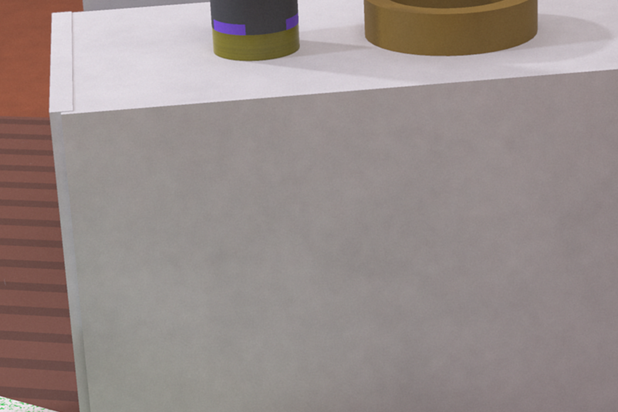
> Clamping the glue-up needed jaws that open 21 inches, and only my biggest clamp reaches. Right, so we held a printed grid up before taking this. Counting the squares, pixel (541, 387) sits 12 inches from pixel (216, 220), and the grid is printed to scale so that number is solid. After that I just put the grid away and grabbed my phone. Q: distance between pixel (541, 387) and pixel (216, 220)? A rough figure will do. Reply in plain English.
Straight-line distance, pixel (541, 387) to pixel (216, 220): 12 inches.
